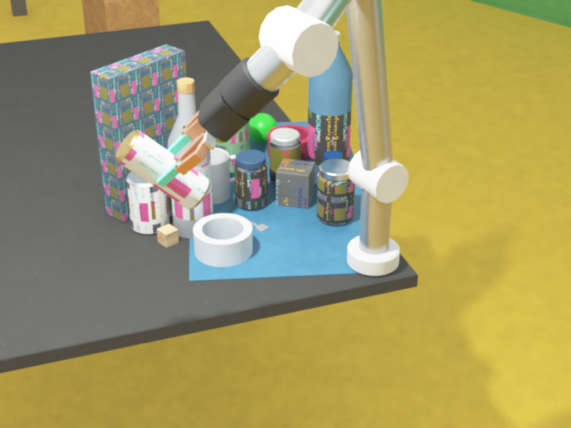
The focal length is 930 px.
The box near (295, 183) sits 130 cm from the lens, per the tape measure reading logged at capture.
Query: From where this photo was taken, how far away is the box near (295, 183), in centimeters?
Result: 130 cm.
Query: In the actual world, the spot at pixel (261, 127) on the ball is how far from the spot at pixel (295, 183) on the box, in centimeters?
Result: ~19.5 cm.
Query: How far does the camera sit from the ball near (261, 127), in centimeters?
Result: ~146.3 cm.
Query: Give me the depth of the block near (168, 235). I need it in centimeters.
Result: ~122.4 cm.
